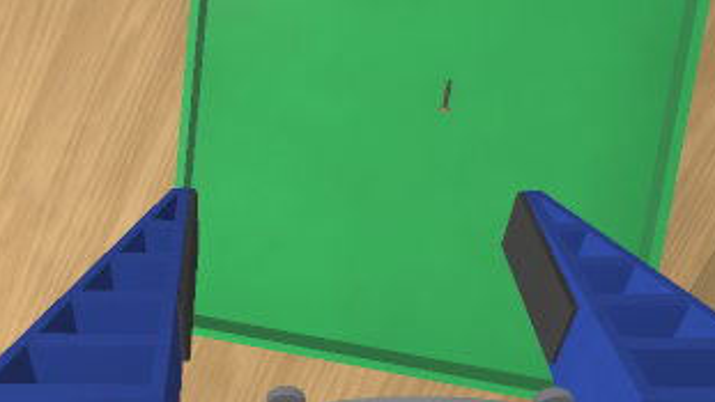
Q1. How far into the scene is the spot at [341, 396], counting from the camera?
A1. 44.2 centimetres.

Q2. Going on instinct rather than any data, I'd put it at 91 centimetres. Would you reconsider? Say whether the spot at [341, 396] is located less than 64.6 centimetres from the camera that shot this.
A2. Yep.

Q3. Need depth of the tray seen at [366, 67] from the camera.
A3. 39.2 centimetres.

